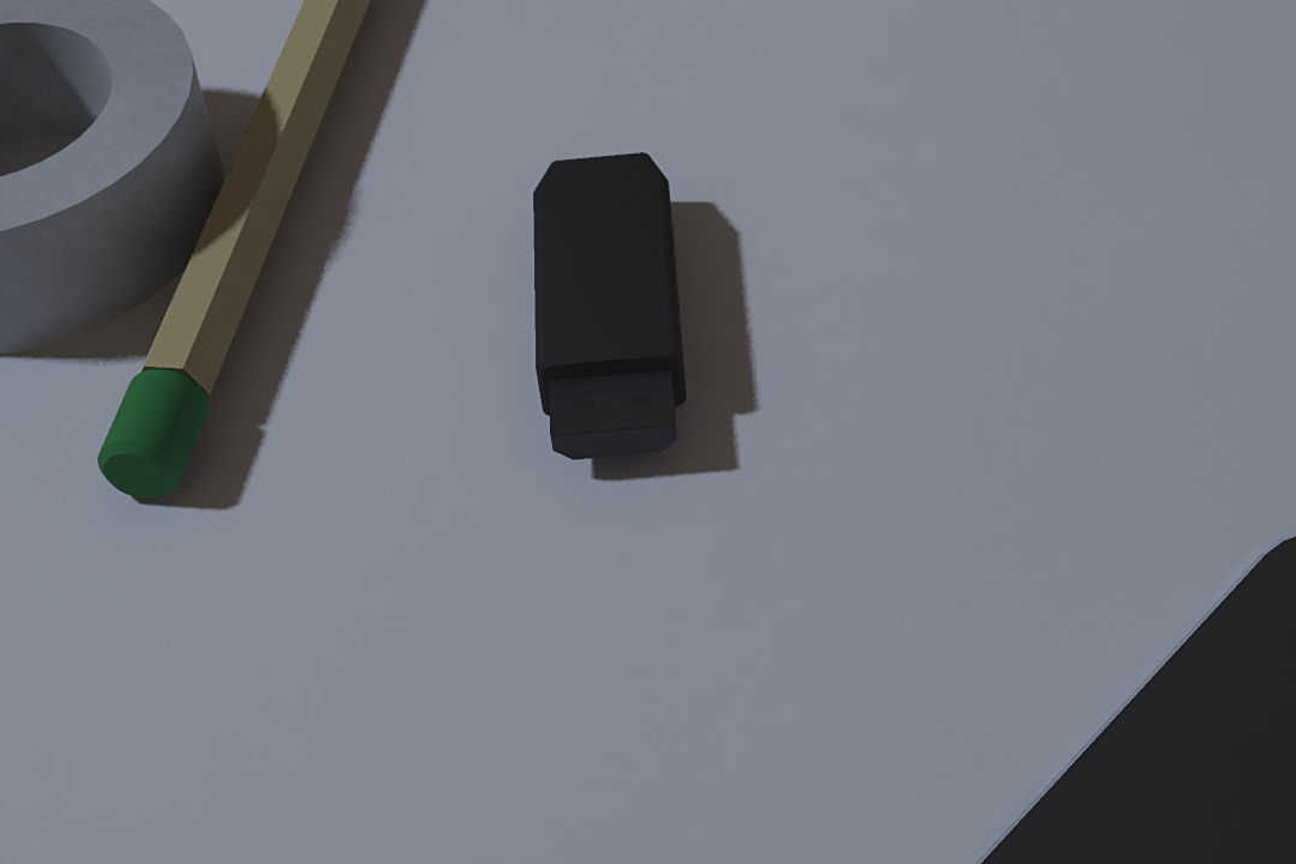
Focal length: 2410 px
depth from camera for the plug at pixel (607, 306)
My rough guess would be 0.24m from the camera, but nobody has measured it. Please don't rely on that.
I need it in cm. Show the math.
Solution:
Actual size: about 1.7 cm
Edges: (536, 311), (678, 300)
Size in the image = sqrt((678 - 536)^2 + (311 - 300)^2) = 142 px
Depth = focal length * actual size / size in the image = 2410 * 1.7 / 142 = 28.9 cm
